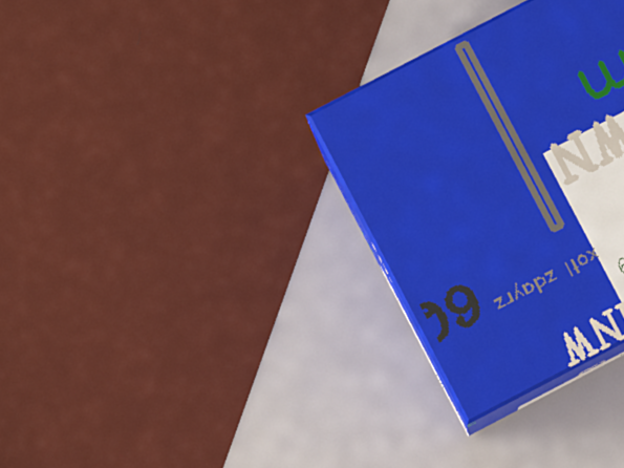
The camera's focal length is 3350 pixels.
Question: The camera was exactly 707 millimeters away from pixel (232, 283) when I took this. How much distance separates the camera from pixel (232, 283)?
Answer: Depth: 707 millimeters.

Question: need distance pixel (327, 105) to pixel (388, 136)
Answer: I get 13 millimeters.

